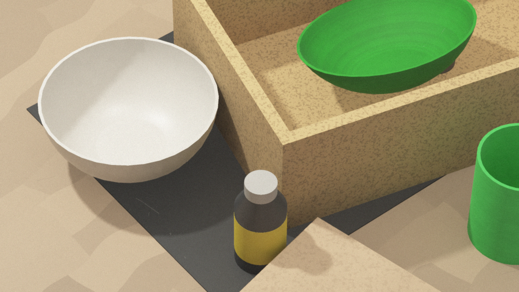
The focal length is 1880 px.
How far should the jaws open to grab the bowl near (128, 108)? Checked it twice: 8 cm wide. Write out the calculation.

True span ≈ 8.0 cm (your figure)
Answer: 8.0 cm
